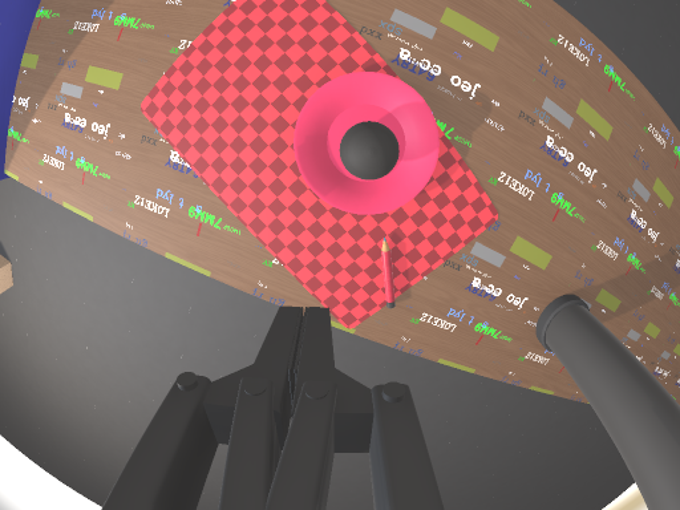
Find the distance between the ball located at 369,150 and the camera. approx. 272 millimeters
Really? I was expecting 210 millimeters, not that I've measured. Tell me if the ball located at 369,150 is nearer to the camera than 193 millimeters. no
